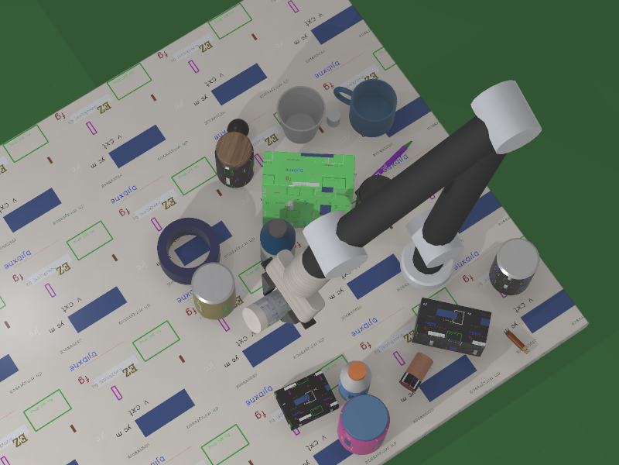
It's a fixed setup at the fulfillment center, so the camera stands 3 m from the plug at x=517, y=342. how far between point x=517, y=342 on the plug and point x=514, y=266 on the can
0.15 m.
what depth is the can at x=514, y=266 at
2.94 m.
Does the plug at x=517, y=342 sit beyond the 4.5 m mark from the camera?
No.
